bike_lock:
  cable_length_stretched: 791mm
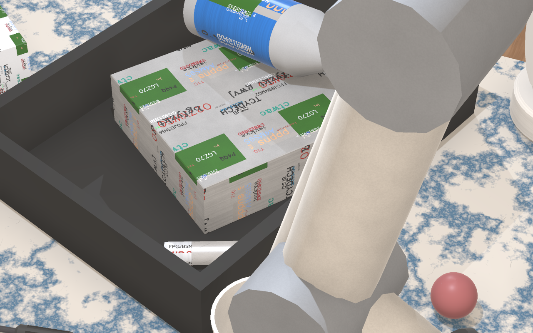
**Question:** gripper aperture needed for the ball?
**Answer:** 39mm

